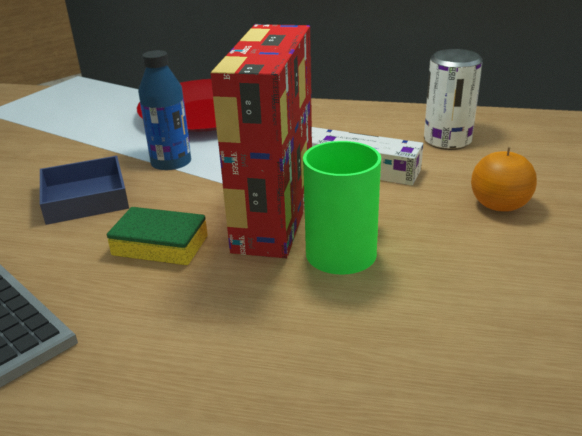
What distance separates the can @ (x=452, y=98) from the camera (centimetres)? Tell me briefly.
It's 80.7cm away.
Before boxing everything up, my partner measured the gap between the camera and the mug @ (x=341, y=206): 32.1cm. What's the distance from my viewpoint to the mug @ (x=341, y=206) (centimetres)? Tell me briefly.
That's given as 32.1cm.
